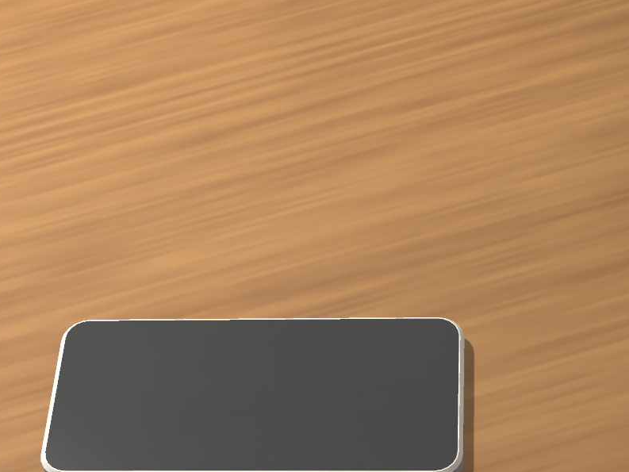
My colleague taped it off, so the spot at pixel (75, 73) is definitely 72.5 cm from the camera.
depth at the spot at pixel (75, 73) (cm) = 72.5
